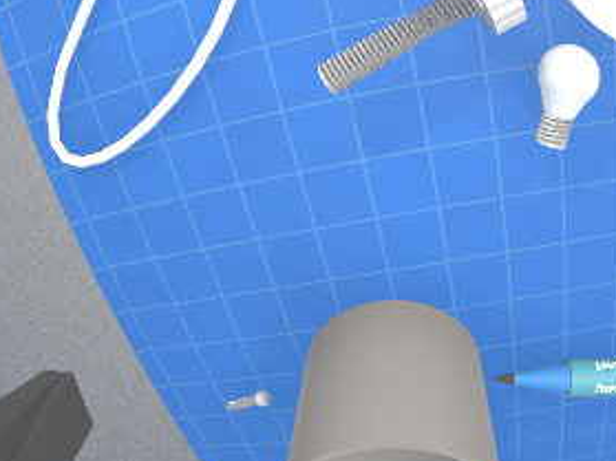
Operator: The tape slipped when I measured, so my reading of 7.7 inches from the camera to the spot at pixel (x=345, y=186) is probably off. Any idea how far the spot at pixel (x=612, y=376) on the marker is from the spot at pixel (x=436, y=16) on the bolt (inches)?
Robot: Around 7.1 inches.
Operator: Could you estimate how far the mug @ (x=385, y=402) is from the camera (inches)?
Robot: Around 7 inches.
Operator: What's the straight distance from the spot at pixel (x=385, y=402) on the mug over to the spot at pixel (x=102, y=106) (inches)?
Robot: Around 6.2 inches.
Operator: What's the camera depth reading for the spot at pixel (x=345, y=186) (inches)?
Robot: Around 8.2 inches.
